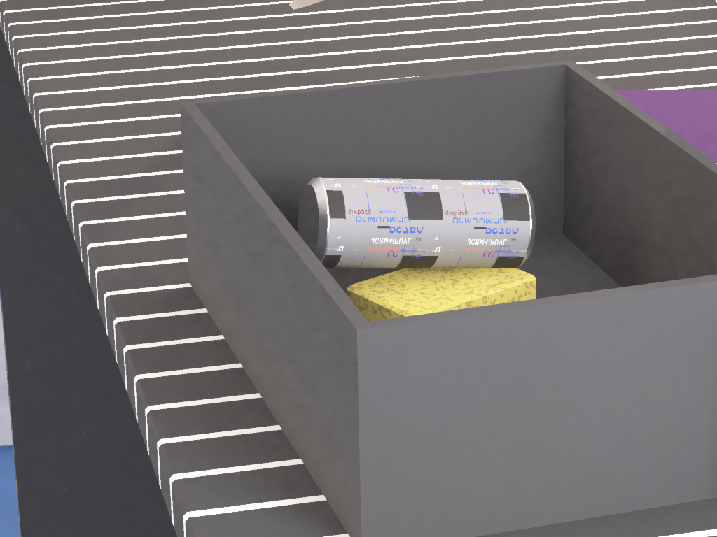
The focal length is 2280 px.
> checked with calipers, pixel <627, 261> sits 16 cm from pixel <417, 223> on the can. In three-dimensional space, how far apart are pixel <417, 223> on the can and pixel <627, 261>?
Taking depth into account, pixel <417, 223> on the can and pixel <627, 261> are 16 cm apart.
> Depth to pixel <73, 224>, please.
The camera sees pixel <73, 224> at a depth of 165 cm.
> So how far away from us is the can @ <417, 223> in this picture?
The range from the camera to the can @ <417, 223> is 137 cm.
